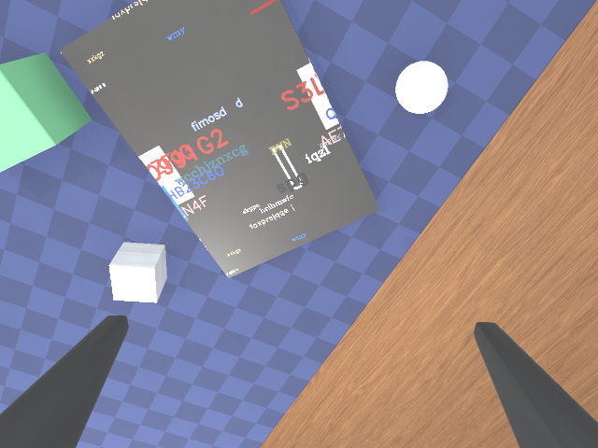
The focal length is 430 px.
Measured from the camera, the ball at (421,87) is 13in away.
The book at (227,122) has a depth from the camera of 14in.
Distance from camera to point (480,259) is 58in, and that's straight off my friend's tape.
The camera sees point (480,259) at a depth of 58in.
